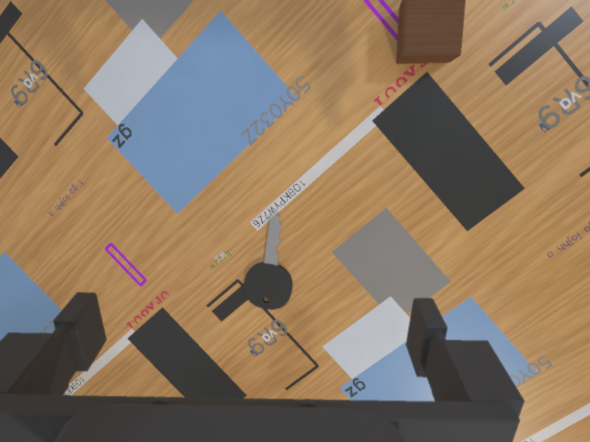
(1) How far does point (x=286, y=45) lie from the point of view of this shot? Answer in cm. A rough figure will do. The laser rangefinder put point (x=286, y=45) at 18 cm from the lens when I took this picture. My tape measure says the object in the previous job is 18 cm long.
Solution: 18
